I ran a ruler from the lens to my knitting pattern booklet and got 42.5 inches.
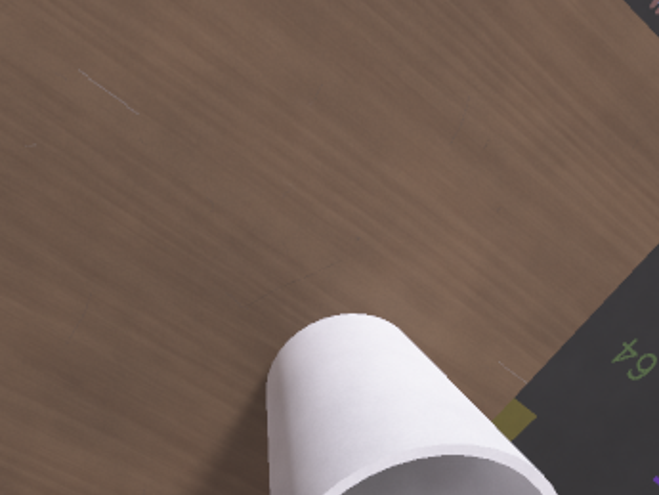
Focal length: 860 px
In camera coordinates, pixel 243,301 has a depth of 10.1 inches.
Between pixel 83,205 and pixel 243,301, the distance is 2.1 inches.
